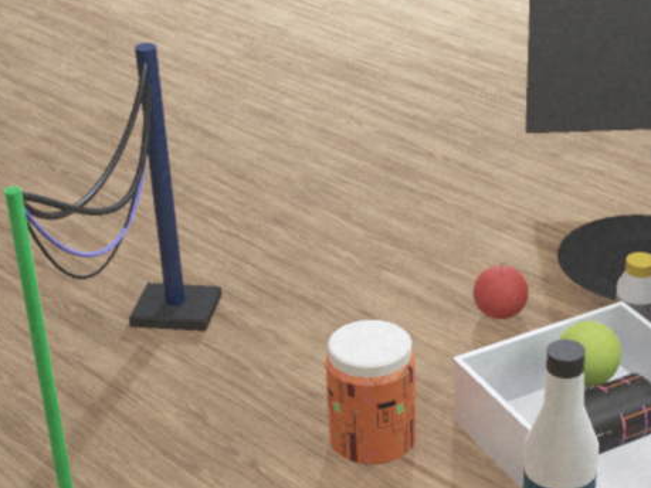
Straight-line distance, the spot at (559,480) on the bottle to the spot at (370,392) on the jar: 23.5 cm.
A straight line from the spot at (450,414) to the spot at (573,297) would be 26.1 cm long.
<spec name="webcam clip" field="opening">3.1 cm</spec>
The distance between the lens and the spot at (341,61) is 222.8 cm.
